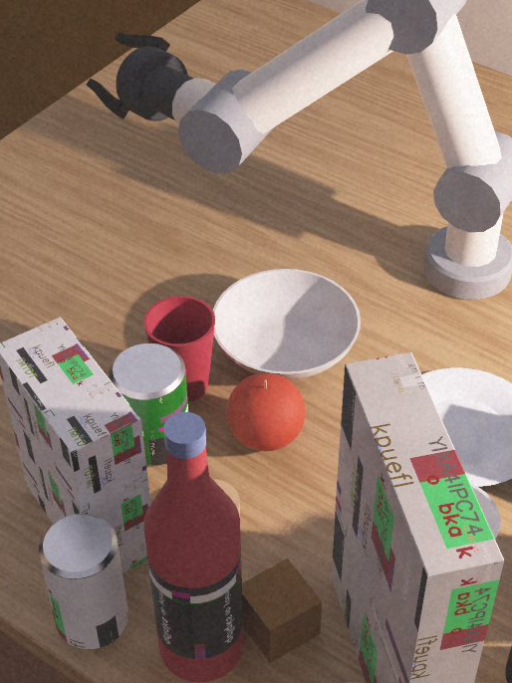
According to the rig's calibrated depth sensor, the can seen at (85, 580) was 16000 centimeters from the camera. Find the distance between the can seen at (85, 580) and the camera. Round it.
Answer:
That 16000 centimeters doesn't fit this picture. I'd estimate 101 centimeters.
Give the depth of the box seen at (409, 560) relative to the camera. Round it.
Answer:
Around 84 centimeters.
